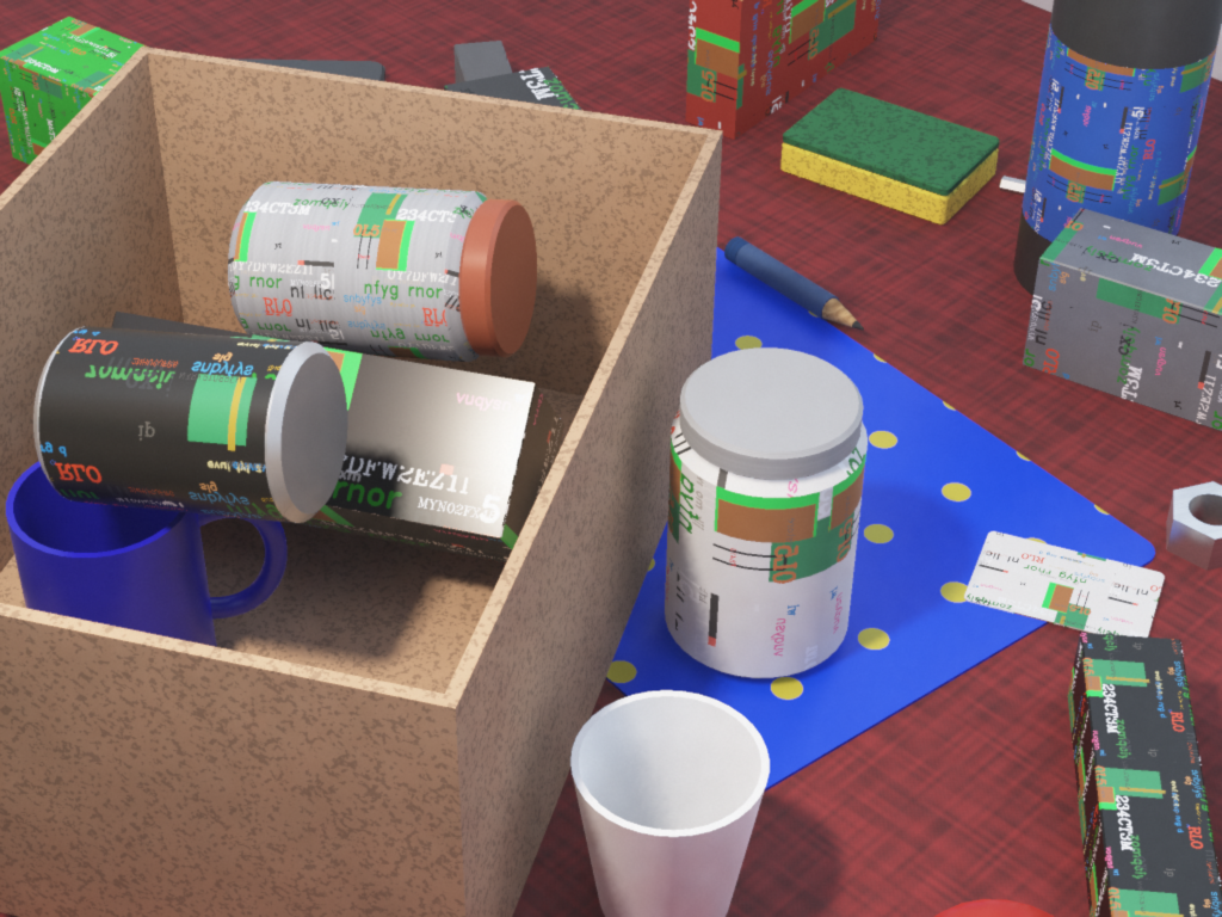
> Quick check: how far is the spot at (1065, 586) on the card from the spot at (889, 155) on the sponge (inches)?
Around 14.3 inches.
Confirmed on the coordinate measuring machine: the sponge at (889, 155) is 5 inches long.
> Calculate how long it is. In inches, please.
5 inches.
